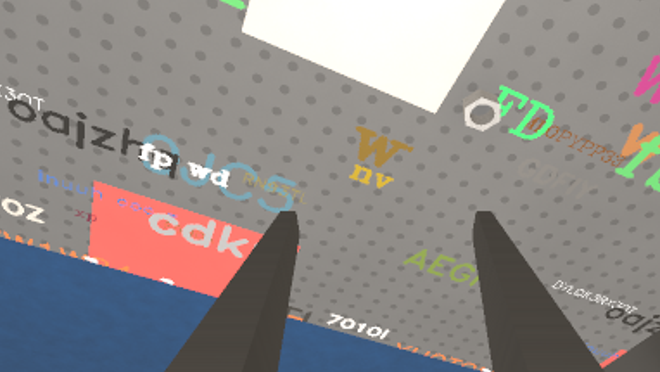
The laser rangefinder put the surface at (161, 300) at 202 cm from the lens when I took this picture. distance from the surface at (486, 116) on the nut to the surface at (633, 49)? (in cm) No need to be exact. 7 cm
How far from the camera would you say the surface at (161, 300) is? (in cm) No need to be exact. 202 cm
